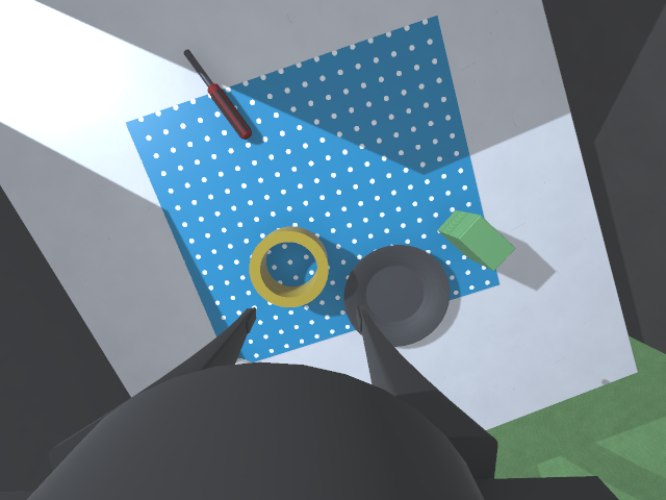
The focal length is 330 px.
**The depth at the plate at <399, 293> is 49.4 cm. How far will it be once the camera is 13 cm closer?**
36.4 cm

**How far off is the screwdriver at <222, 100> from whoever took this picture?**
42.3 cm

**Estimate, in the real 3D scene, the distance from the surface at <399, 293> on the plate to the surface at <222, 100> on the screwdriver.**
35.8 cm

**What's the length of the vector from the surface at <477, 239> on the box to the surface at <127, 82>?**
49.1 cm

